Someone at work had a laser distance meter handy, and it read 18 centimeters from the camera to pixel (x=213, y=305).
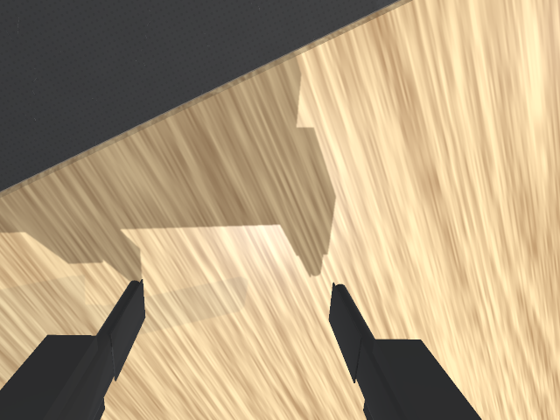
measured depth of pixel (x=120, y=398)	19.2 centimeters
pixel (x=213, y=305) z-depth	18 centimeters
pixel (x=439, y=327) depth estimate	21.2 centimeters
